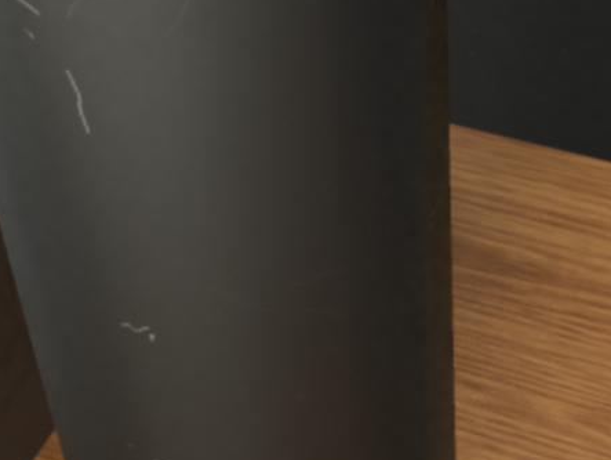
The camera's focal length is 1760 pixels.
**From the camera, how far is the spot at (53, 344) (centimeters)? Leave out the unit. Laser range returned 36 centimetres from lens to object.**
36

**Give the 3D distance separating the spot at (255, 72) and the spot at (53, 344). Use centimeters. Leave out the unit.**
9.5

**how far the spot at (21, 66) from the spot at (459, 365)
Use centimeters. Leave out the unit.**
68.6

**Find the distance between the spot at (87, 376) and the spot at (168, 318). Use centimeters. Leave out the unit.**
3.4

